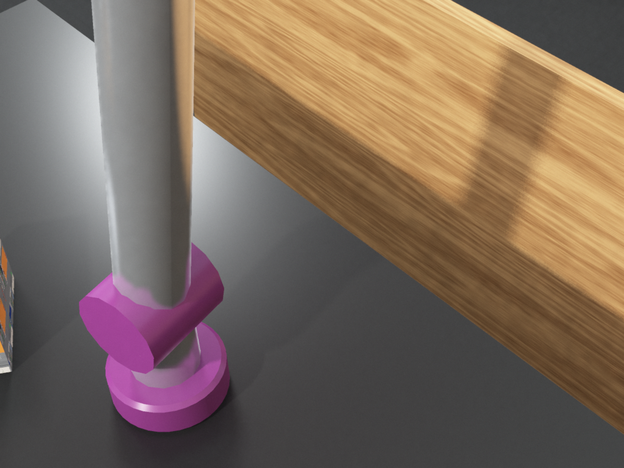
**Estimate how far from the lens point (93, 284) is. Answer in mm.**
1030

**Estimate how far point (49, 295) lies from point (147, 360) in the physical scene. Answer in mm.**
223

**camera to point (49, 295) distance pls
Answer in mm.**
1022

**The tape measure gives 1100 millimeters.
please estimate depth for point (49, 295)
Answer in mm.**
1100

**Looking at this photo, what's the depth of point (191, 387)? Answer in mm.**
967

